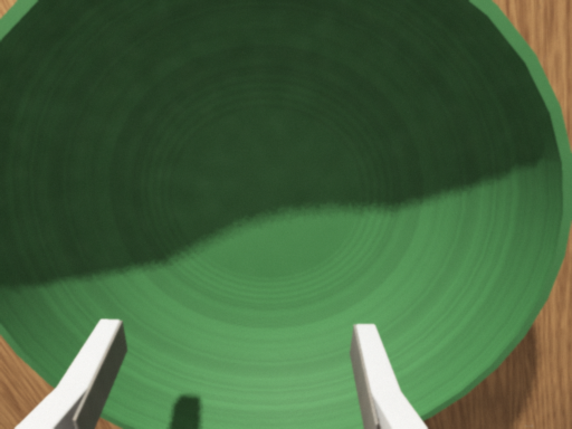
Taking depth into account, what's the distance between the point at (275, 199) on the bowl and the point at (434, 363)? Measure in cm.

Somewhere around 9.2 centimetres.

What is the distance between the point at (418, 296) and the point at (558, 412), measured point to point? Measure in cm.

Around 13.9 centimetres.

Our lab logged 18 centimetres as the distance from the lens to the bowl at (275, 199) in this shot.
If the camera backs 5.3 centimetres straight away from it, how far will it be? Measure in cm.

It works out to 23.3 centimetres.

